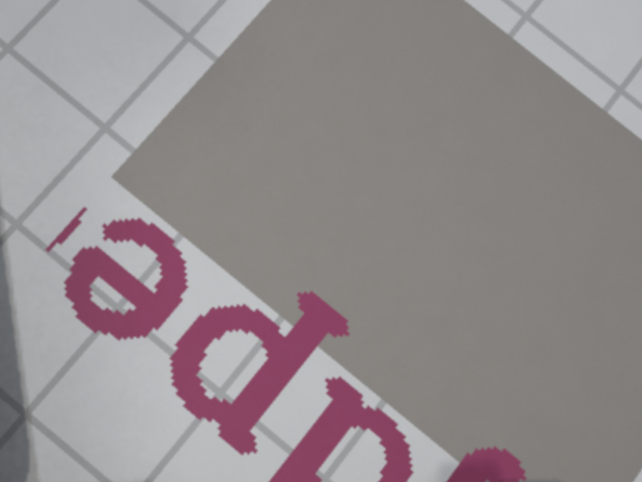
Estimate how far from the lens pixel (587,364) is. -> That's 12 cm.
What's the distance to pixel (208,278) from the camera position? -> About 11.6 cm from the camera.
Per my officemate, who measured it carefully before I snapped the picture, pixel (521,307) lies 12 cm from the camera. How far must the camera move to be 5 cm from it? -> It works out to 7 cm.
